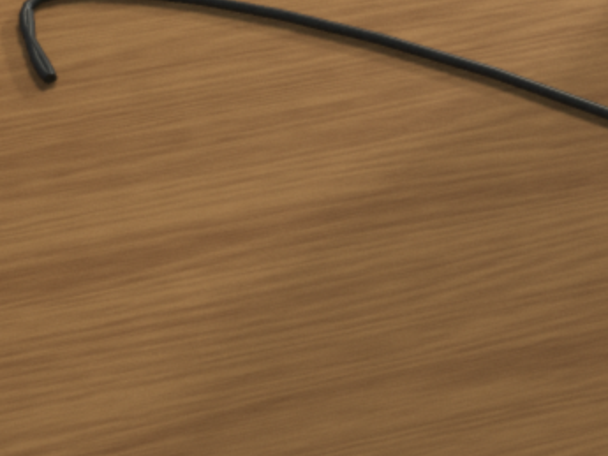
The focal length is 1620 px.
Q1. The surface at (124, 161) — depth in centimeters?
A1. 61.8

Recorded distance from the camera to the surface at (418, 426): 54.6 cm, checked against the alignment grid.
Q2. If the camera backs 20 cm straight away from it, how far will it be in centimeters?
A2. 74.6

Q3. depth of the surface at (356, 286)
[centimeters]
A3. 59.2

